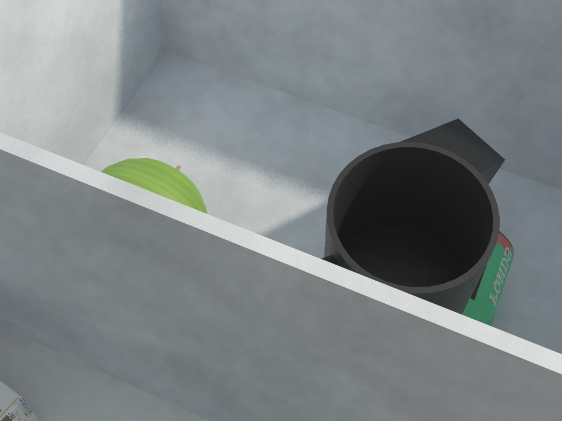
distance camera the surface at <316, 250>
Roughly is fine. approximately 53 cm
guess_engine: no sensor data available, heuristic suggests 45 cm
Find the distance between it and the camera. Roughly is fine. approximately 53 cm
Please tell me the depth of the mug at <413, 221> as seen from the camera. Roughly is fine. approximately 44 cm
